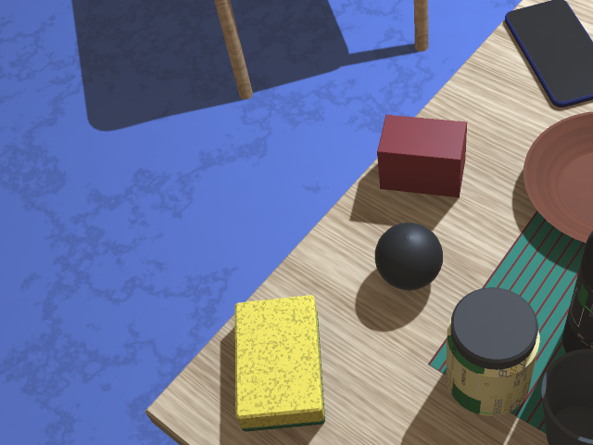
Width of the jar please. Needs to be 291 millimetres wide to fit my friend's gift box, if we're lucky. 66 millimetres
